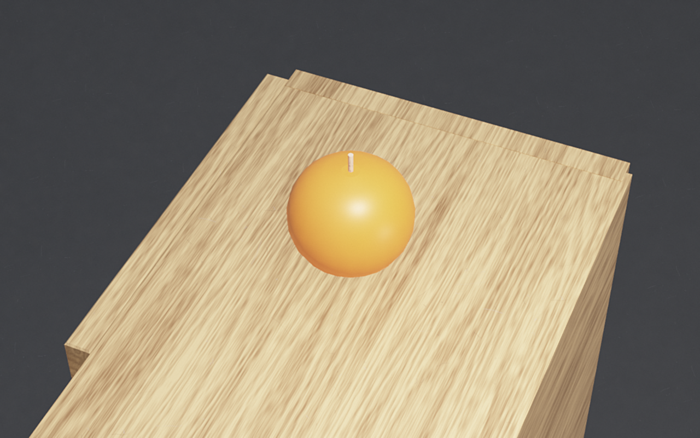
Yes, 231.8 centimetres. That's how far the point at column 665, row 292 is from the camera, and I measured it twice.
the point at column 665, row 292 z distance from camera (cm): 231.8
